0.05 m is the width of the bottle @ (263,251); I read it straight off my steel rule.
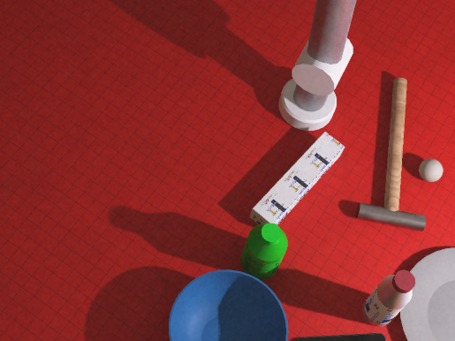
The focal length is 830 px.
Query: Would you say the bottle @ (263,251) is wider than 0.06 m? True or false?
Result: false
